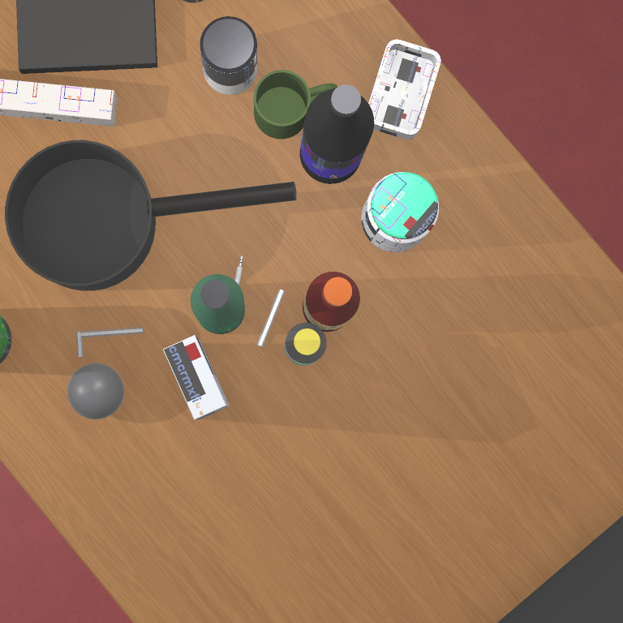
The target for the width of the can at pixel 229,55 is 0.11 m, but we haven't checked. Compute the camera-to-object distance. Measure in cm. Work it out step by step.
Real size ≈ 6.3 cm
Edges: (201, 55), (256, 55)
Size in pixels = 256 - 201 = 55 px
Focal length ≈ 1420 px
Depth = focal length · real size / size in pixels = 1420 · 6.3 / 55 = 162.7 cm
